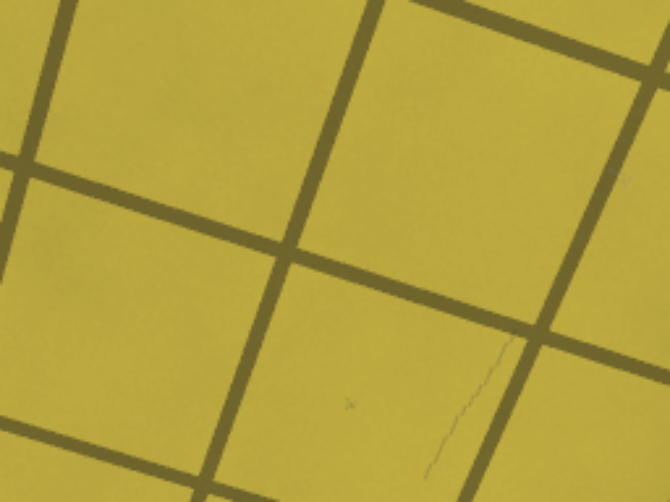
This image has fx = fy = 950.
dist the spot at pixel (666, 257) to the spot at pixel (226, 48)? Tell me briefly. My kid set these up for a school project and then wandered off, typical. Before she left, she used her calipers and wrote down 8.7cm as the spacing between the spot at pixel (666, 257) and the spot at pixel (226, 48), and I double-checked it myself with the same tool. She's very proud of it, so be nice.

8.7cm

